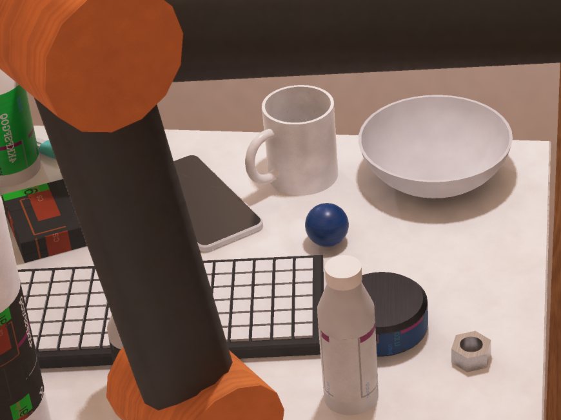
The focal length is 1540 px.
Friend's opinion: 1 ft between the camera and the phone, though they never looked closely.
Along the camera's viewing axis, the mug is 5 ft out.
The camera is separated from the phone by 5 ft.
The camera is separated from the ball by 5 ft.
